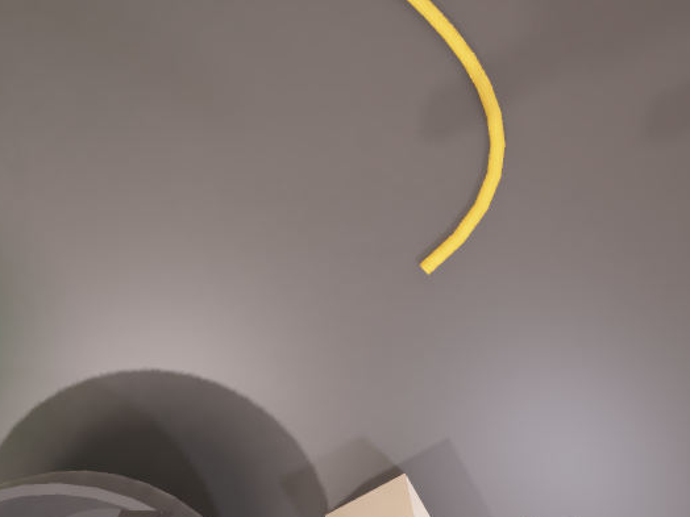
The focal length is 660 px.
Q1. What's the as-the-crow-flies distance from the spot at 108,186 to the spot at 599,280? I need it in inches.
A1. About 6.3 in

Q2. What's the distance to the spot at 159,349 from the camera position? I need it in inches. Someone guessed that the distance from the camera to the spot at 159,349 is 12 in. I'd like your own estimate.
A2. About 8.4 in

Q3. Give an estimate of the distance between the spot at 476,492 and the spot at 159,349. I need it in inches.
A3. About 4.5 in

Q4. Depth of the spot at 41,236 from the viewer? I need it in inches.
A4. About 8.3 in

